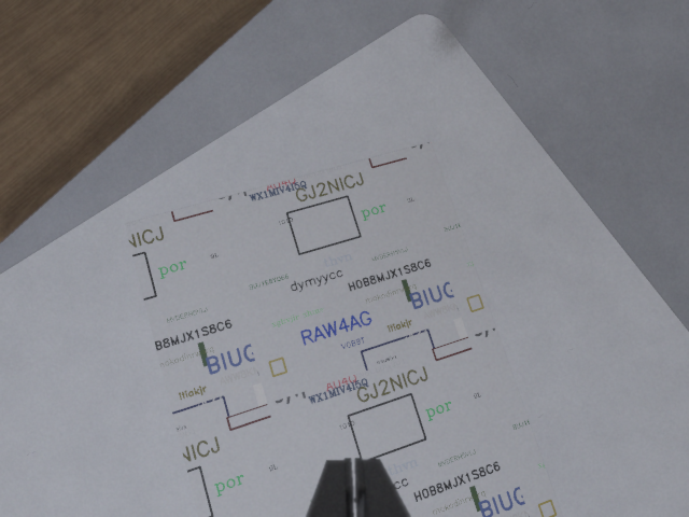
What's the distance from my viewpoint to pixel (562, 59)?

33.8 cm.

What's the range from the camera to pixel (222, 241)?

29.1 cm.

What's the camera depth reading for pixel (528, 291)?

30.5 cm.

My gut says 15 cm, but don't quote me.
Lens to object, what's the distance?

30.5 cm.

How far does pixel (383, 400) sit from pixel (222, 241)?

14.4 cm.

